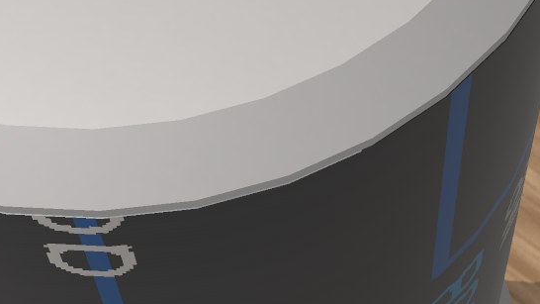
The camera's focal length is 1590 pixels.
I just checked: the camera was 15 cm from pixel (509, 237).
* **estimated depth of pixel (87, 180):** 10 cm
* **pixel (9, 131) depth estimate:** 10 cm
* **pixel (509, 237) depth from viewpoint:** 15 cm
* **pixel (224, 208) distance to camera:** 10 cm
